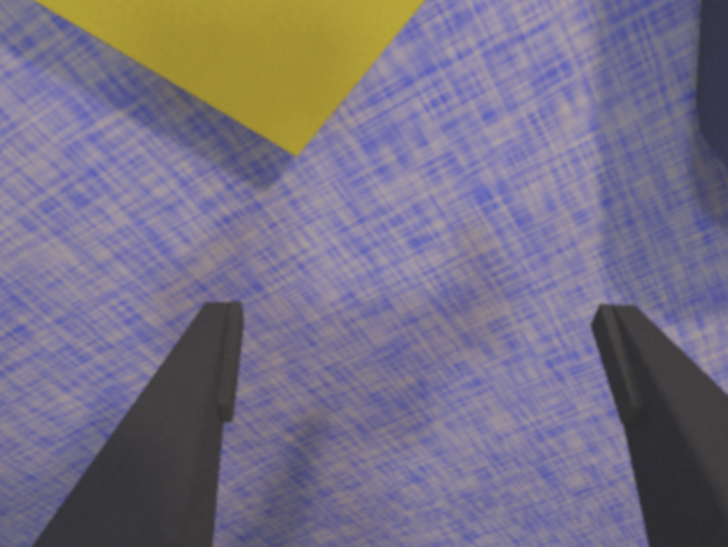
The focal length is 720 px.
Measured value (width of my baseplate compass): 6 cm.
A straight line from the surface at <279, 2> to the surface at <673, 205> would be 17 cm long.
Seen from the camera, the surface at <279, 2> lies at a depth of 19 cm.
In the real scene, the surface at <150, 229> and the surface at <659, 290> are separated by 21 cm, point to point.
